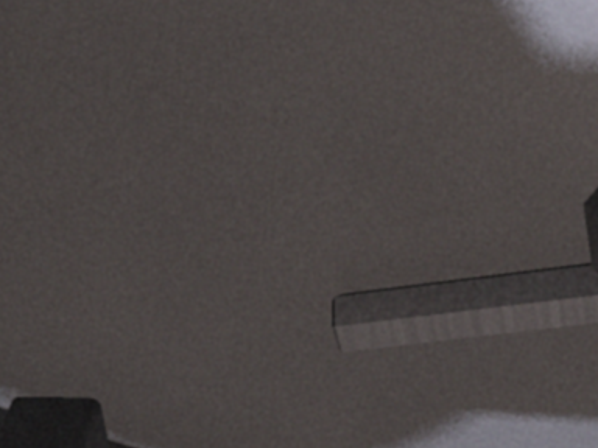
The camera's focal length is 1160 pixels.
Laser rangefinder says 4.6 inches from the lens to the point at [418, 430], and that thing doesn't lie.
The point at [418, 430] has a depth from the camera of 4.6 inches.
